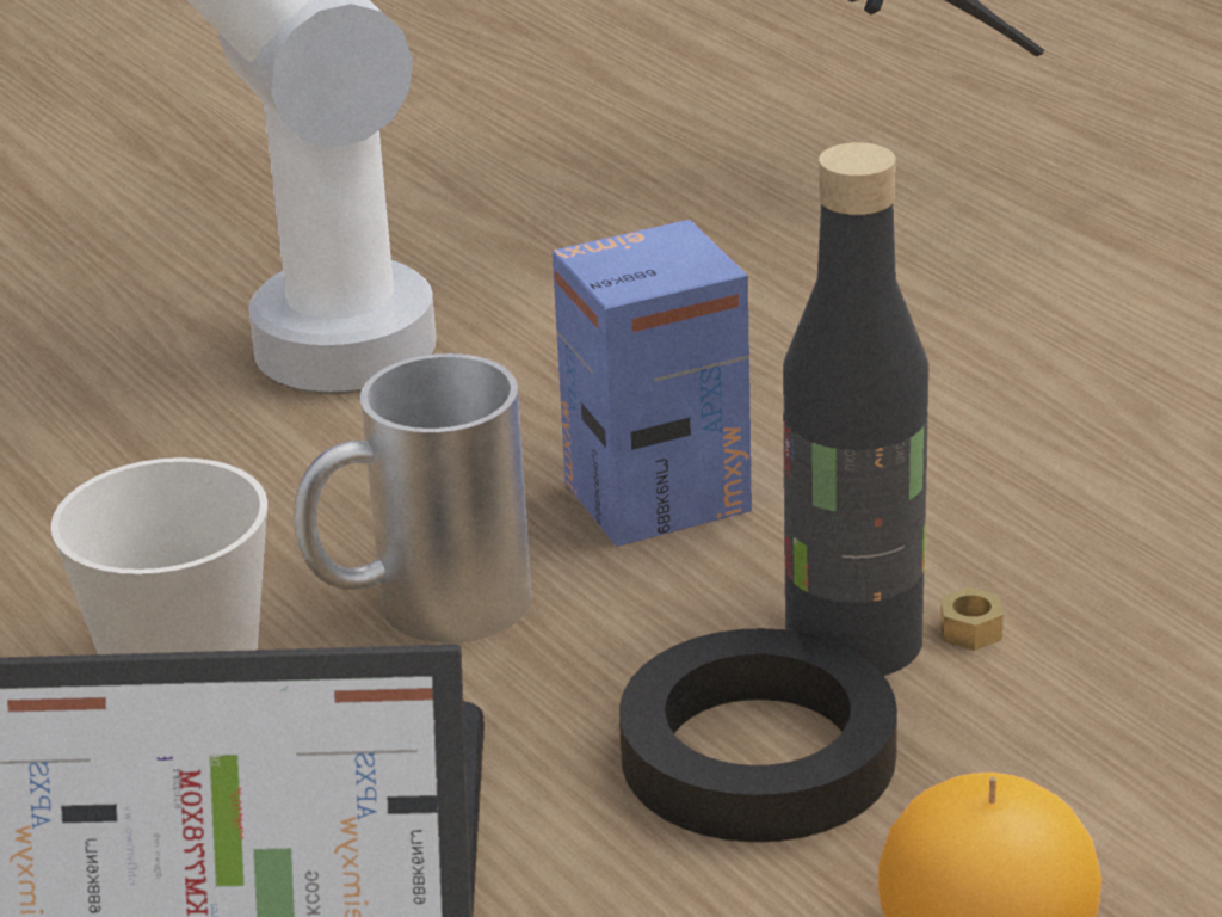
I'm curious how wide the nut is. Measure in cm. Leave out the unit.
2.7
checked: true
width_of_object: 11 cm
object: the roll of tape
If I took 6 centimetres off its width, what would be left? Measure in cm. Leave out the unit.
5
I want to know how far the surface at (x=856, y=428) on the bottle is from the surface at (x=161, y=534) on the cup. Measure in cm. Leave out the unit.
31.2
